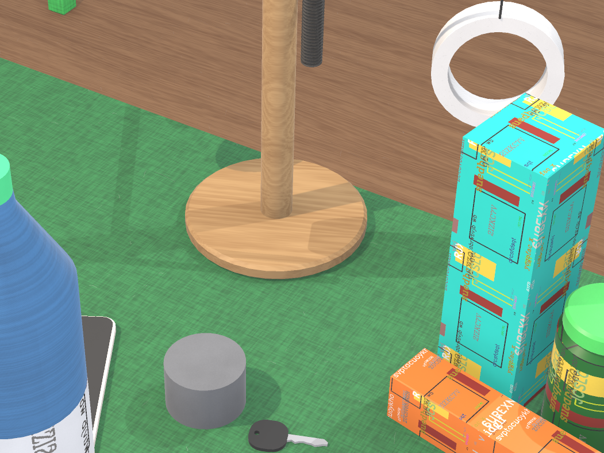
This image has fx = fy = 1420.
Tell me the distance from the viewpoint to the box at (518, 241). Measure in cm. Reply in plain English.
The depth at the box at (518, 241) is 93.2 cm.
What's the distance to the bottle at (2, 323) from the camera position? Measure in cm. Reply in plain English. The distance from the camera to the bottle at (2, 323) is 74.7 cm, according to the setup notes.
The bottle at (2, 323) is at a depth of 74.7 cm.
